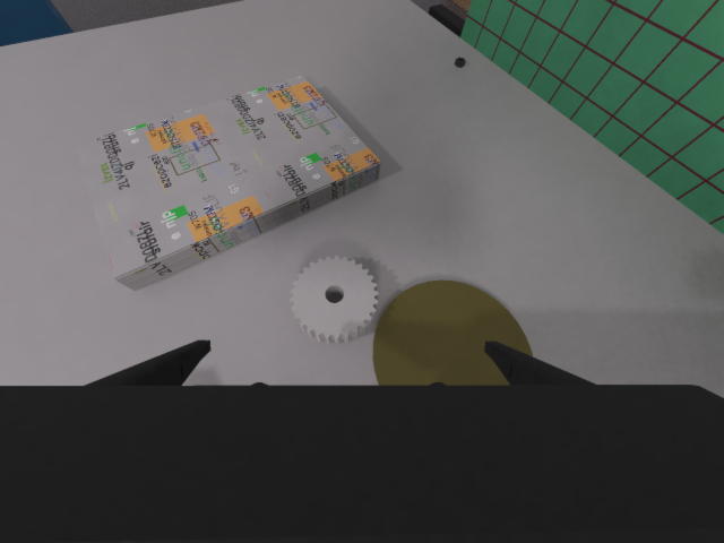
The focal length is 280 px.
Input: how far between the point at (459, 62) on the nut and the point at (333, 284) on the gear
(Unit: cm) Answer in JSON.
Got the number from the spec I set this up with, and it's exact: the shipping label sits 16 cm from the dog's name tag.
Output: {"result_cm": 29}
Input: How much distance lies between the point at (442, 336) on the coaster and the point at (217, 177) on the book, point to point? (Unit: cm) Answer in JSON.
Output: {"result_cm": 18}
